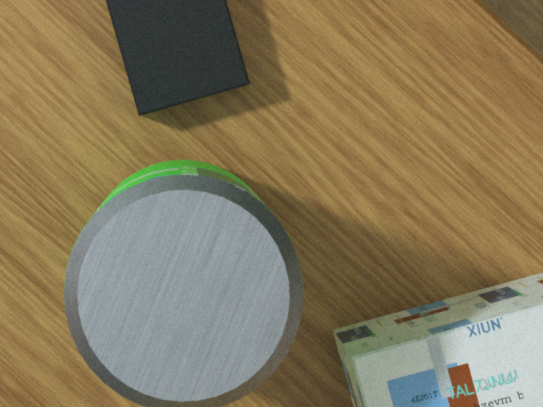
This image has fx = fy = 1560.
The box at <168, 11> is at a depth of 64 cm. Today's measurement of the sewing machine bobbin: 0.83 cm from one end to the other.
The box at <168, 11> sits 64 cm from the camera.
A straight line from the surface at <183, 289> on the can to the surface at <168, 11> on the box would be 16 cm long.
